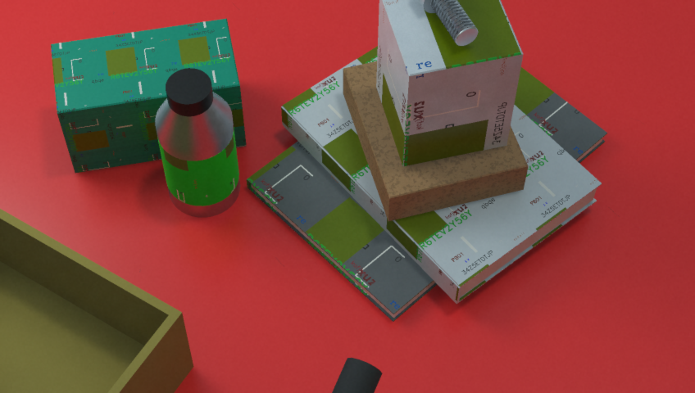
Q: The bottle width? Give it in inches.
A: 2 in
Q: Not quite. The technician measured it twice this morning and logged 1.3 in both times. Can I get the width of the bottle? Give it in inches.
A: 1.3 in
